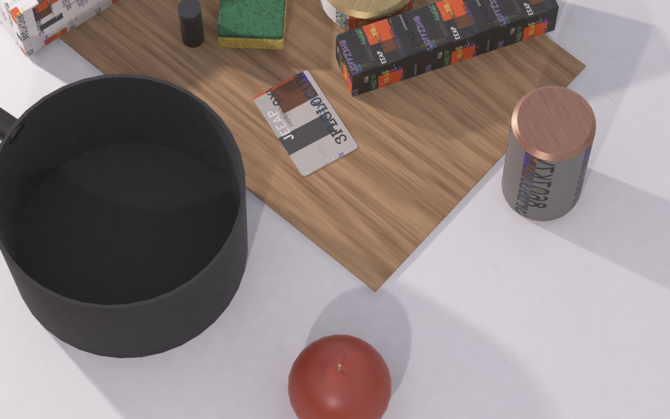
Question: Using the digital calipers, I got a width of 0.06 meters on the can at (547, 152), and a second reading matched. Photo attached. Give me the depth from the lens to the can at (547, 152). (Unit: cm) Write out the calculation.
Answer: True size = 6.0 cm (from the question)
Opposite edges: (507, 146), (588, 160)
Apparent size = √((588 - 507)² + (160 - 146)²) = 82 px
Focal length ≈ 2090 px
Distance = focal length × true size / apparent size = 2090 × 6.0 / 82 = 152.9 cm
